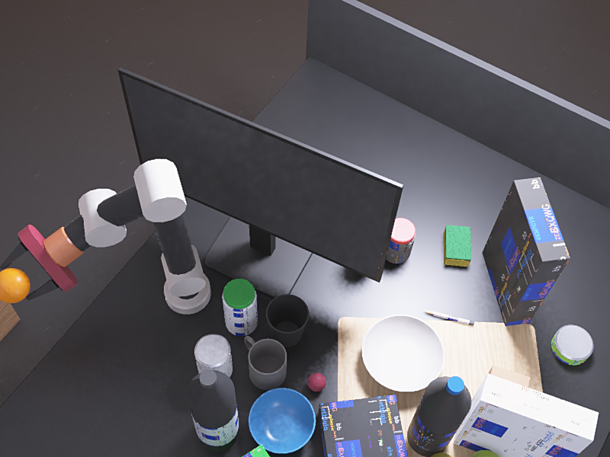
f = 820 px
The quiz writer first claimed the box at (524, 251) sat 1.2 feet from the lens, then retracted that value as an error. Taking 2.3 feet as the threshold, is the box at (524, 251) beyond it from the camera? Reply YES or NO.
YES.
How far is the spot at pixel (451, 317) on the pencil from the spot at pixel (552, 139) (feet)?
1.7 feet.
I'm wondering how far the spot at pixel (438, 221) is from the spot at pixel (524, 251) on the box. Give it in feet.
1.1 feet.
